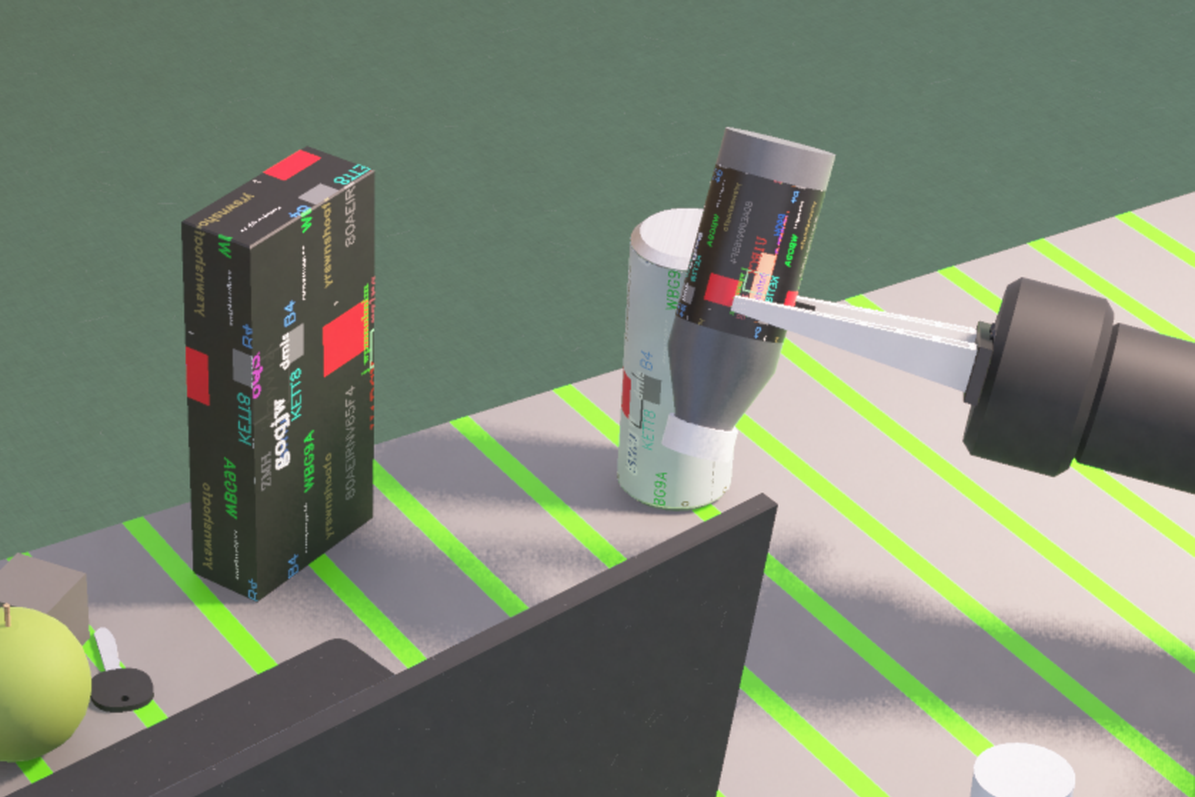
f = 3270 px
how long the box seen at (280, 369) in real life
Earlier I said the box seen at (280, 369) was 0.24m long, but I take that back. close to 0.19m
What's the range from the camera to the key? Close to 1.41m.
